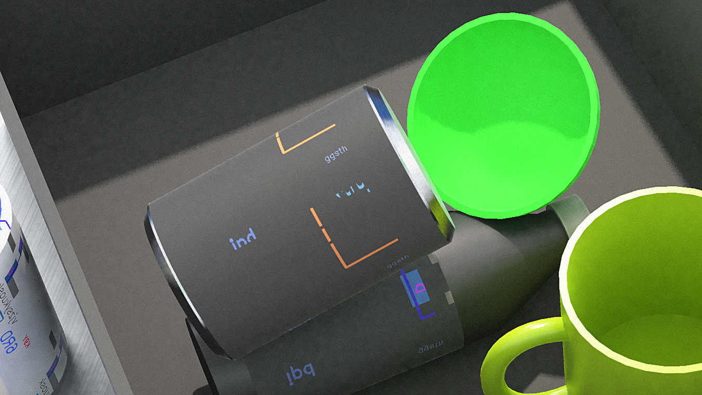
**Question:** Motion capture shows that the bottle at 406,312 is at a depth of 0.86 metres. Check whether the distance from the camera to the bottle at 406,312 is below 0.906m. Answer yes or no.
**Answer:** yes

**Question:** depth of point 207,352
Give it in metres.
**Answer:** Depth: 0.852m.

